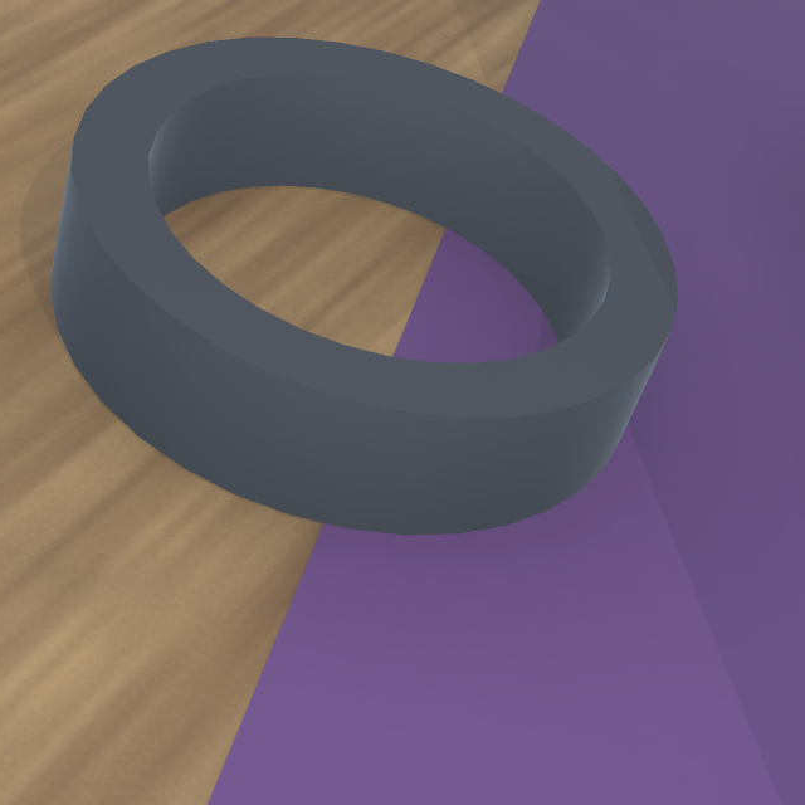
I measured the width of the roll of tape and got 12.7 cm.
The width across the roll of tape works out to 12.7 cm.
